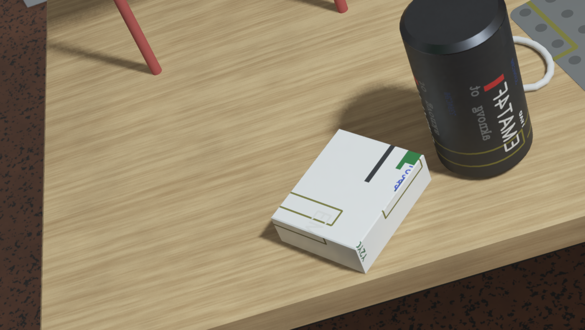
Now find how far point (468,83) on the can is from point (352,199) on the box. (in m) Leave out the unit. 0.112
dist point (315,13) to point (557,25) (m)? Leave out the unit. 0.199
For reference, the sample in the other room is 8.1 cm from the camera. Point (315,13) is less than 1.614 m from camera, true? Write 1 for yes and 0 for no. 1
